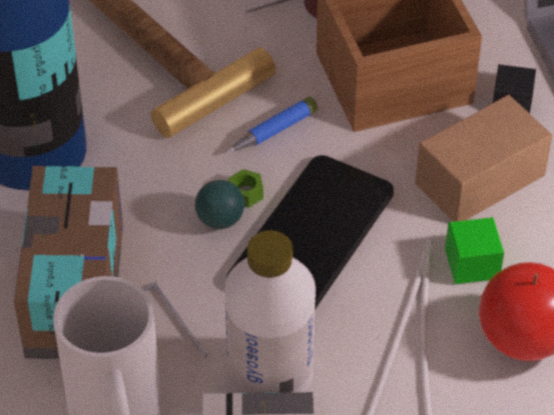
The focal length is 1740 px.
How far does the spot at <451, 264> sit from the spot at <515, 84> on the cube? 0.178 metres.
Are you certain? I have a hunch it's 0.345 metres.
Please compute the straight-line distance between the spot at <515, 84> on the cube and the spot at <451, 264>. 0.178 metres.
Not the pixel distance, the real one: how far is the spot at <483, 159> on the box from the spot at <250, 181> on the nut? 0.183 metres.
